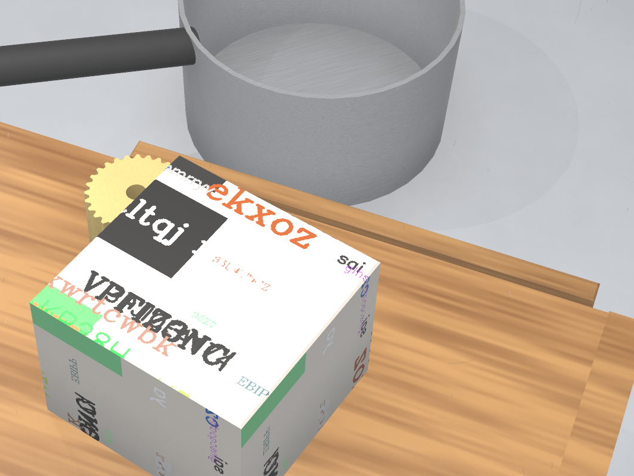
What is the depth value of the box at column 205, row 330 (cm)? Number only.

46.9

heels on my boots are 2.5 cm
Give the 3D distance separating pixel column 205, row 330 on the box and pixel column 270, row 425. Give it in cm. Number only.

3.6

